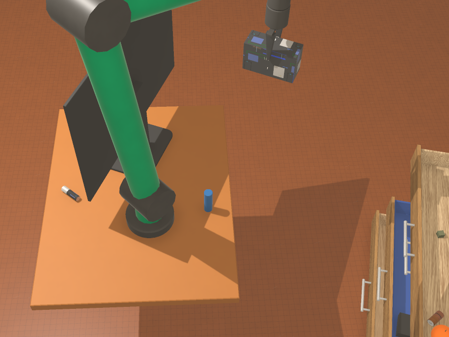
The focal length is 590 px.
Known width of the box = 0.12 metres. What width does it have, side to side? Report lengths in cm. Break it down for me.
True size = 12.0 cm (as stated)
So the width is 12.0 cm.
